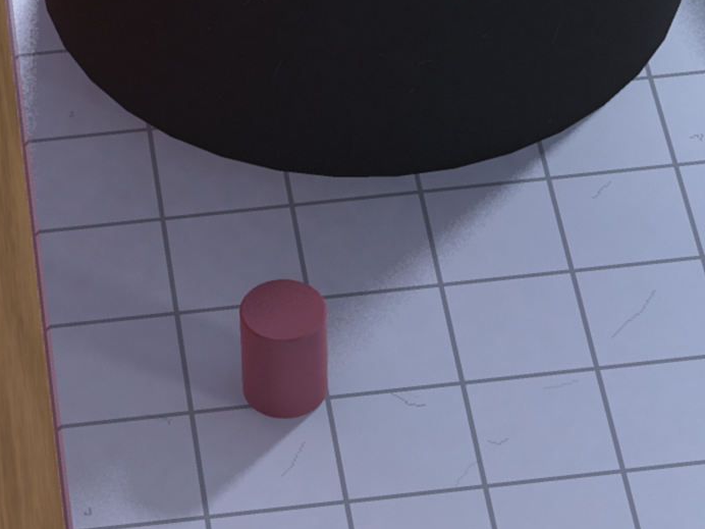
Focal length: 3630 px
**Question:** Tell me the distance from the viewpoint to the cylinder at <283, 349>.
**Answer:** Around 37.1 inches

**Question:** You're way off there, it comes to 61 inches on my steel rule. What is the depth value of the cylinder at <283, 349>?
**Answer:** 61 inches

